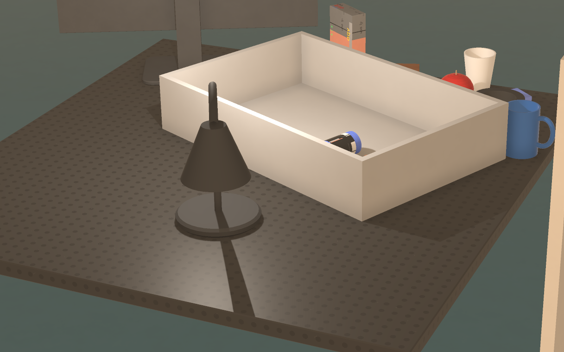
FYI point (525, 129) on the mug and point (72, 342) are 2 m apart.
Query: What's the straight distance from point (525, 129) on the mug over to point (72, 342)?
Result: 2 m, as you mentioned.
